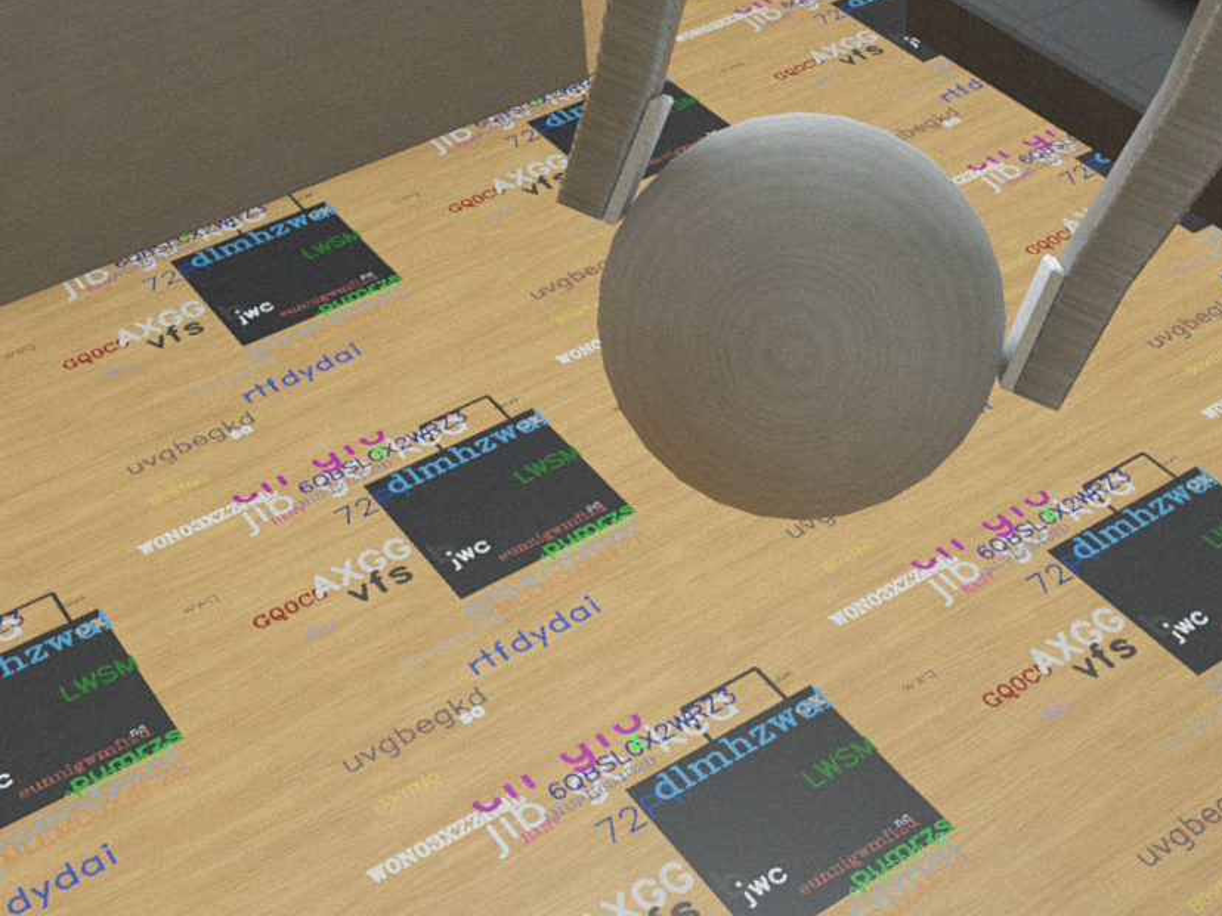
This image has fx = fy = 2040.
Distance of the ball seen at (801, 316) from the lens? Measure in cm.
30.2
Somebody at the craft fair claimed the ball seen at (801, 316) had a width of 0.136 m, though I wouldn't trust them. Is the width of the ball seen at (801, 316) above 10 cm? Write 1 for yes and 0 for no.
0
